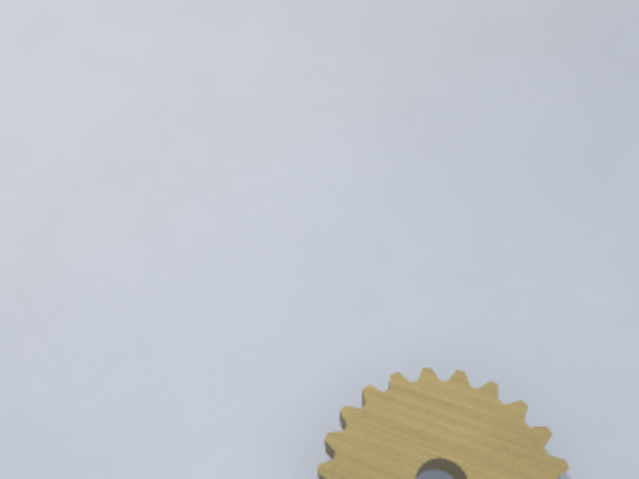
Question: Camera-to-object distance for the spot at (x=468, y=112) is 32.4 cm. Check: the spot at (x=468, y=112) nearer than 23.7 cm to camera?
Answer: no

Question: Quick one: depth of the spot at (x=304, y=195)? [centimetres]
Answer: 30.4 cm

